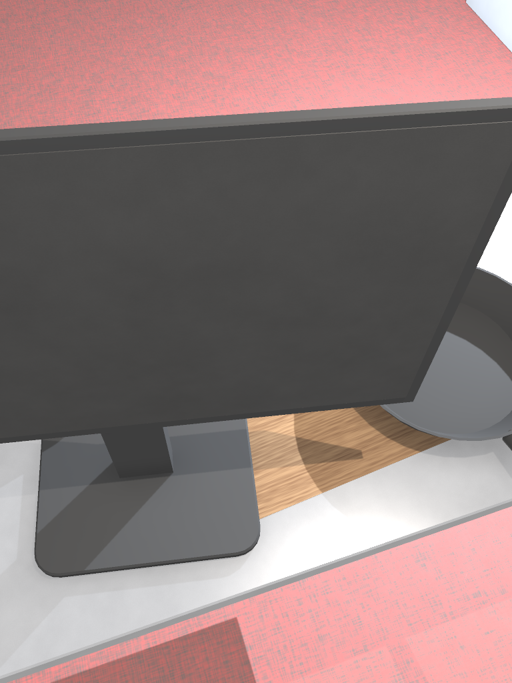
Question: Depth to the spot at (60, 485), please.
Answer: 658 millimeters

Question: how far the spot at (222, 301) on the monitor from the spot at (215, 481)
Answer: 300 millimeters

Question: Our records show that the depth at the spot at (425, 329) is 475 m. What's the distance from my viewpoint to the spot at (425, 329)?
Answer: That 475 m doesn't fit this picture. I'd estimate 475 millimeters.

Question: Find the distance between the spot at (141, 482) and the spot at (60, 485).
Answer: 82 millimeters

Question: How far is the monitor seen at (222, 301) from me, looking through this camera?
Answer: 417 millimeters

